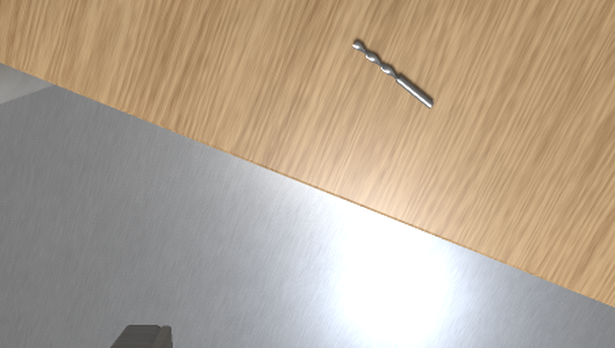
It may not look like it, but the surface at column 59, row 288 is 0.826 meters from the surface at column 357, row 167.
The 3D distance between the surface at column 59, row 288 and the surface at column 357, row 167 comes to 0.826 meters.
